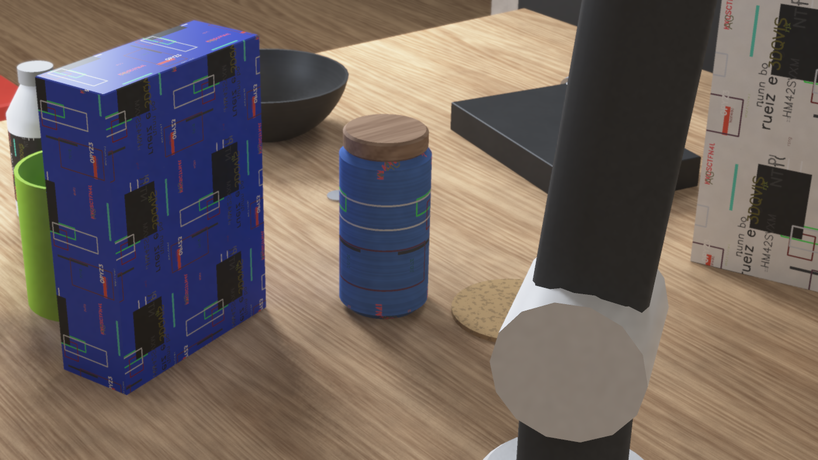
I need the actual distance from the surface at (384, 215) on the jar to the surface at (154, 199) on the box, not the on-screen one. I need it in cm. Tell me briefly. ~18 cm
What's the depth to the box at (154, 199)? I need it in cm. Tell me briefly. 93.7 cm.
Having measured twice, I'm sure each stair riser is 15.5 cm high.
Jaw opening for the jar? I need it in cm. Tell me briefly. That'd be about 6.9 cm.
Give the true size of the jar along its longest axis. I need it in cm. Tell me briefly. 15.7 cm, roughly.
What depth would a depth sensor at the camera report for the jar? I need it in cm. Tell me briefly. The camera is 102.8 cm from the jar.
